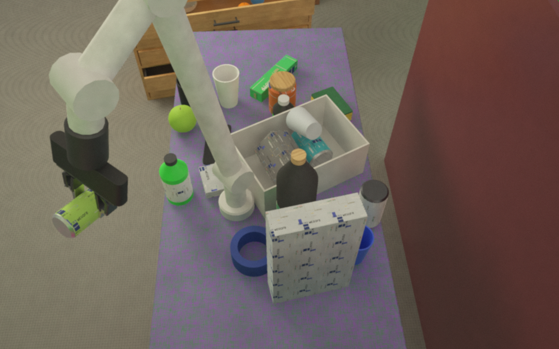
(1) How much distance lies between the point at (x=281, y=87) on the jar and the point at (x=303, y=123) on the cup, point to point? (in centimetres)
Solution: Approximately 17.4 cm.
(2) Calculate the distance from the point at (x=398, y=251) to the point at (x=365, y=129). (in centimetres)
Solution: Approximately 67.6 cm.
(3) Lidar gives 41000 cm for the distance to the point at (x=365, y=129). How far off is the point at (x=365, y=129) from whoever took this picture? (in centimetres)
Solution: About 246.7 cm, going by the photo. Is 41000 cm a typo?
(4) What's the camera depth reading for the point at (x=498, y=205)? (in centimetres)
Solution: Approximately 122.4 cm.
